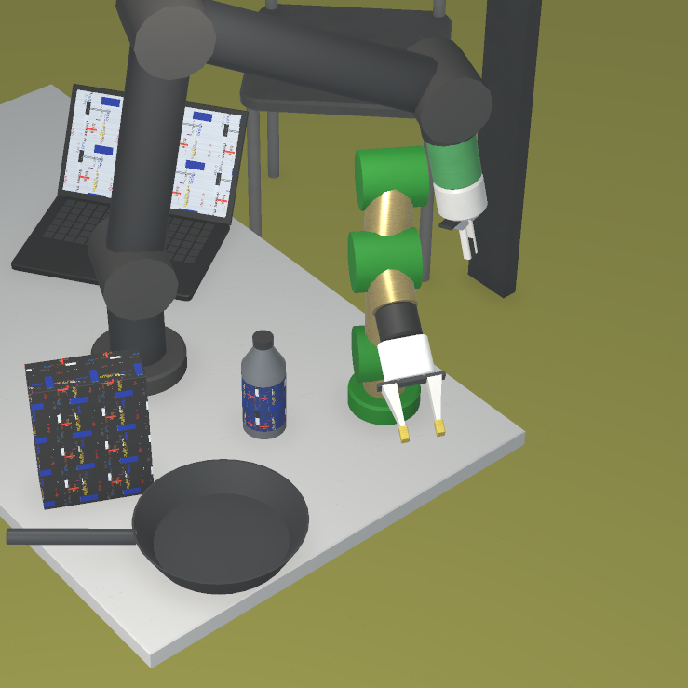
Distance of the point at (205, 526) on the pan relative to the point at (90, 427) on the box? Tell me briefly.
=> Approximately 0.21 m.
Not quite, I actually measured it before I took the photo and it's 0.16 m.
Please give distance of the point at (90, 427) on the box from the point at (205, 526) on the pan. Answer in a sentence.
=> The stated value is 0.16 m.
